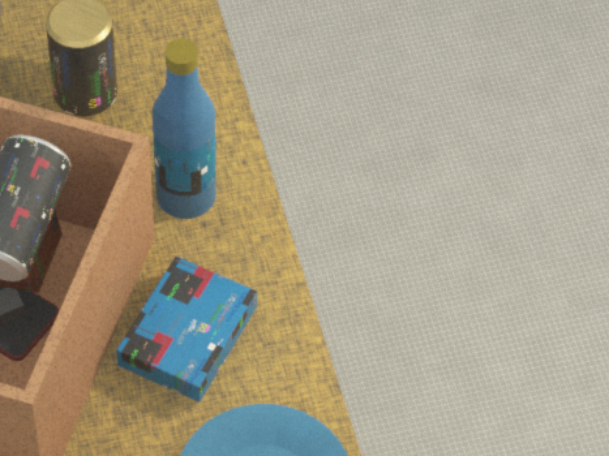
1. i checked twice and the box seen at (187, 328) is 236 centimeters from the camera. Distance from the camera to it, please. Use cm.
That's 236 centimeters.
